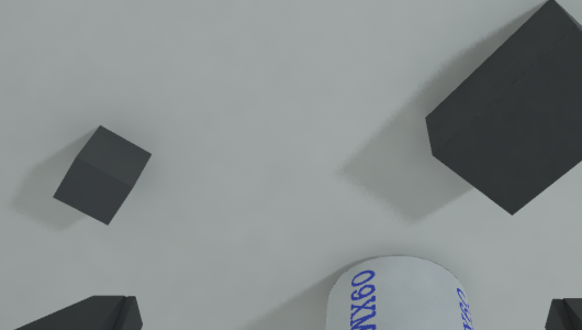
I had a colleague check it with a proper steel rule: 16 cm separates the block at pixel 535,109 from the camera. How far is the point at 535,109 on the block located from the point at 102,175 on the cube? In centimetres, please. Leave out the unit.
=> 13.4
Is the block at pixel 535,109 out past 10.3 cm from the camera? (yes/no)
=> yes
